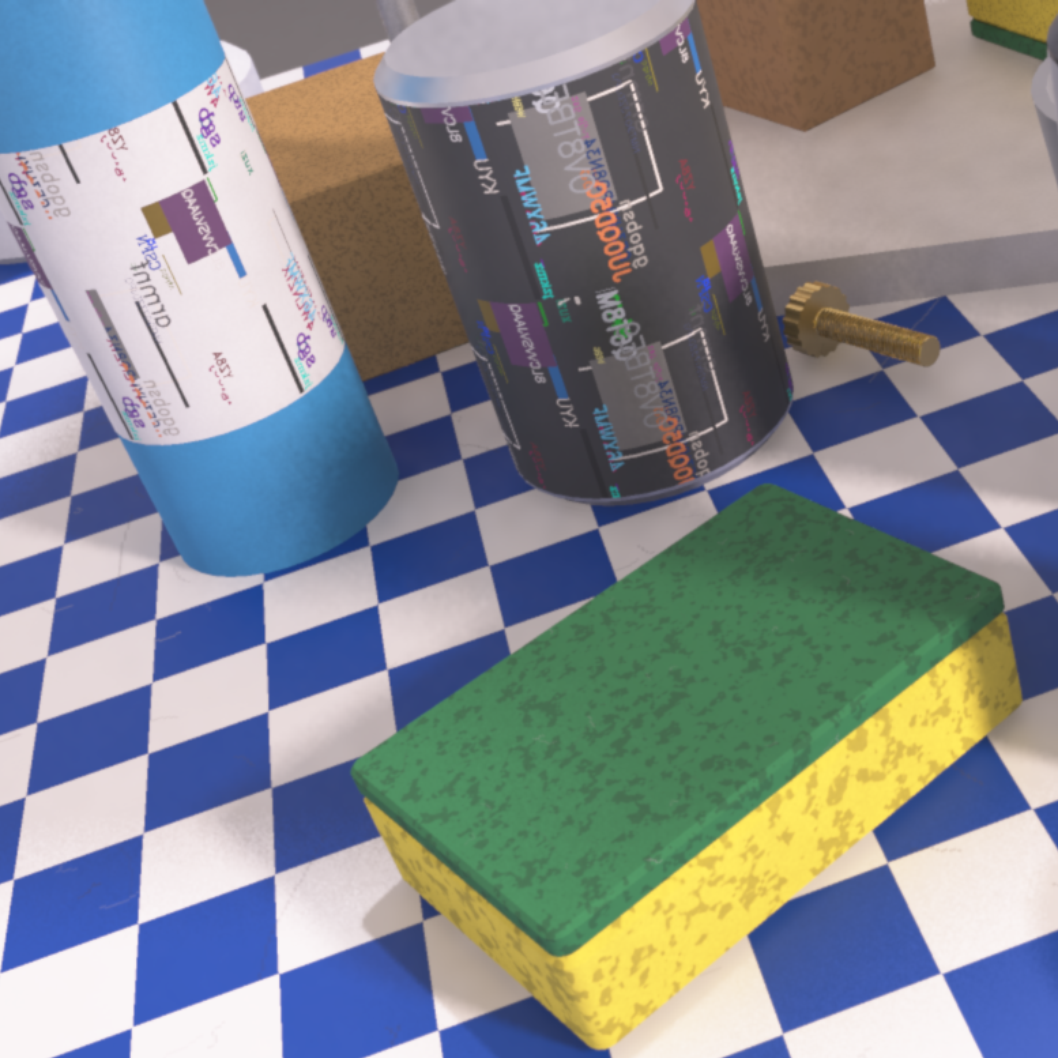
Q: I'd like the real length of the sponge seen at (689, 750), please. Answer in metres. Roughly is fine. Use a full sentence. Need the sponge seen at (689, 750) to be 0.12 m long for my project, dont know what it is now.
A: The true length of the sponge seen at (689, 750), not its pixel size, is 0.11 m.
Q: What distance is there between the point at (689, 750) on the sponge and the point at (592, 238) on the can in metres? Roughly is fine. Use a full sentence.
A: Taking depth into account, the point at (689, 750) on the sponge and the point at (592, 238) on the can are 0.13 m apart.
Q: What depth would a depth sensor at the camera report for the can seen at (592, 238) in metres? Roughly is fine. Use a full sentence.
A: In camera coordinates, the can seen at (592, 238) has a depth of 0.37 m.
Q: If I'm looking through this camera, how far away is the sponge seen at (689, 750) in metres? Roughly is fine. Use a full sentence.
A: Relative to the camera, the sponge seen at (689, 750) sits at a depth of 0.29 m.
